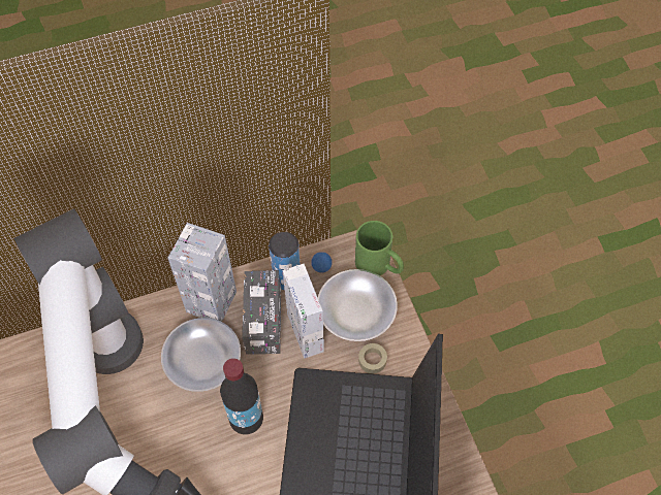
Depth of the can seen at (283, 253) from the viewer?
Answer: 1.54 meters
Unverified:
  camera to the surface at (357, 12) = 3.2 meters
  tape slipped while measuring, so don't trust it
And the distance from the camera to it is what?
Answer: 3 meters
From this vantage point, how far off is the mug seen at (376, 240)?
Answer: 1.67 meters
